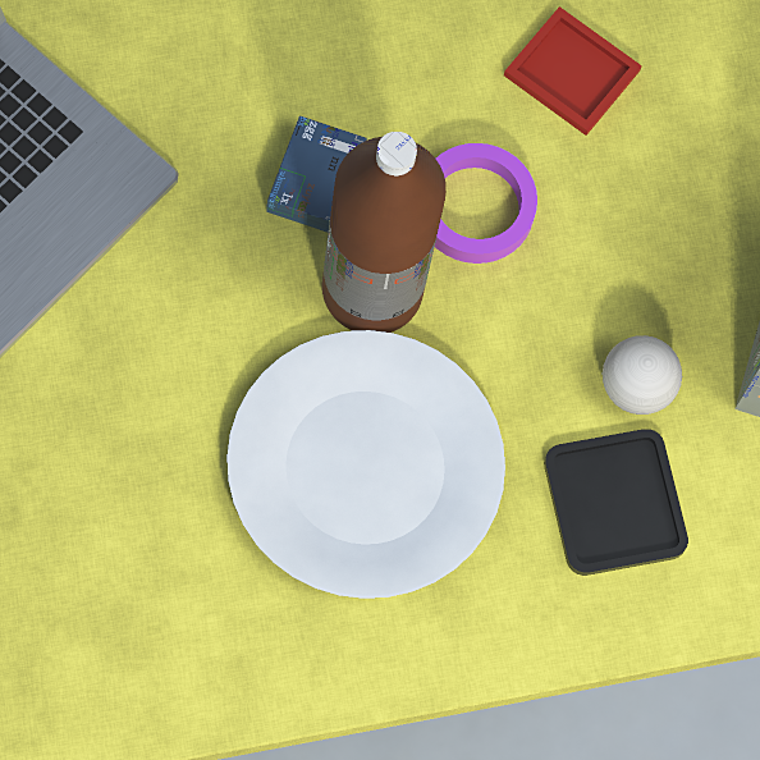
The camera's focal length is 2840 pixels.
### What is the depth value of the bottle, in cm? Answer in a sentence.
The camera is 221 cm from the bottle.

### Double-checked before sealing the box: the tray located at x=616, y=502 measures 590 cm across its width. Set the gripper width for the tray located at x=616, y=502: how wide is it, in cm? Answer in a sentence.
About 10 cm, going by the photo. Is 590 cm a typo?

